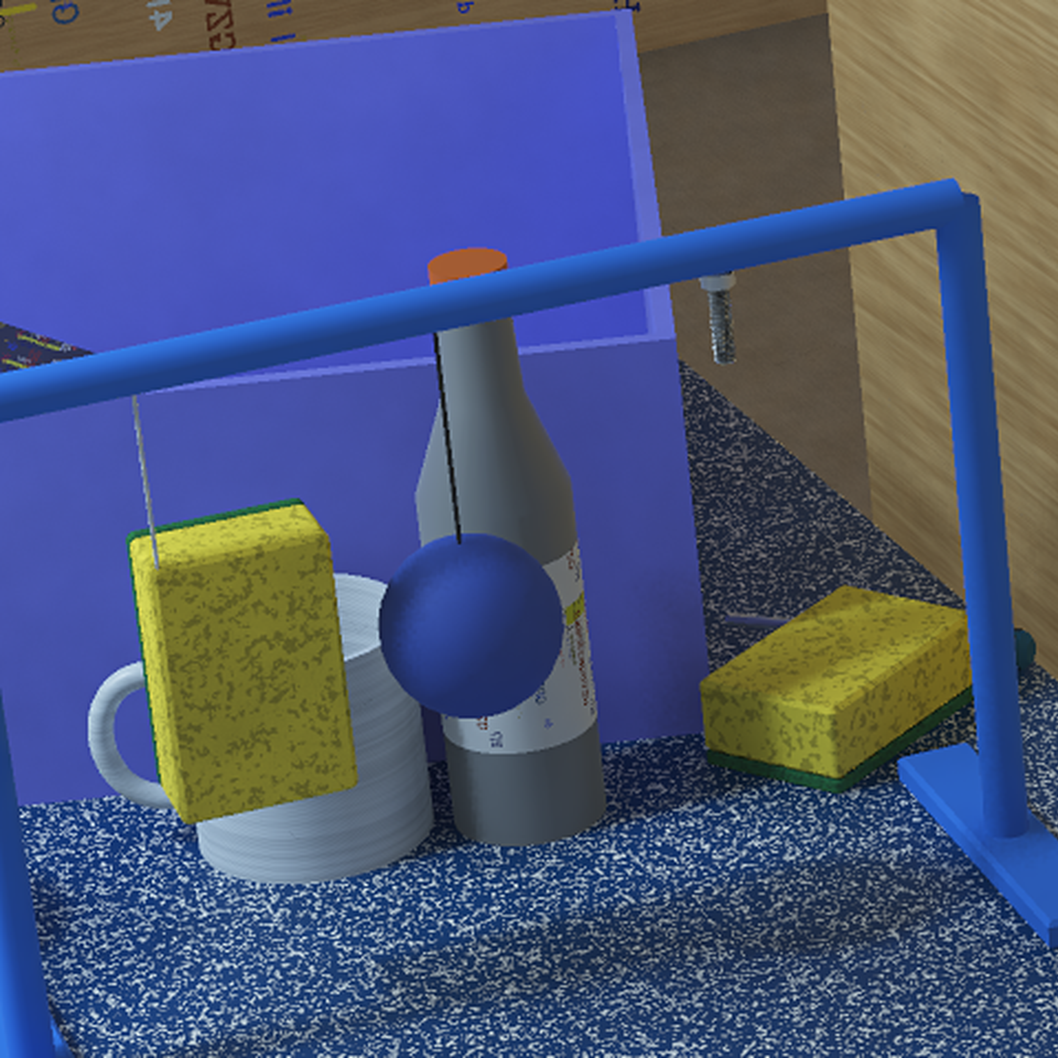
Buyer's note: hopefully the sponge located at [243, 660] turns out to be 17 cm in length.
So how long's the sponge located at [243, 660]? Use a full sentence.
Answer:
The overall length of the sponge located at [243, 660] works out to 11 cm.
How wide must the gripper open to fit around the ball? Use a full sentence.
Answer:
For the ball, the width is 7 cm.
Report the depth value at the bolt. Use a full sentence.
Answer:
The depth of the bolt is 225 cm.
